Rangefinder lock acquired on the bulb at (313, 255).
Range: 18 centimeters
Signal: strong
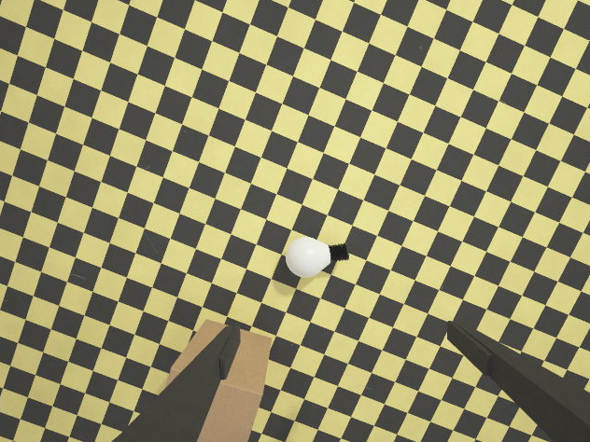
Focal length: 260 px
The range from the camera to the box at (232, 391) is 15.3 centimeters.
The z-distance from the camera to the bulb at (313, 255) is 18 centimeters.
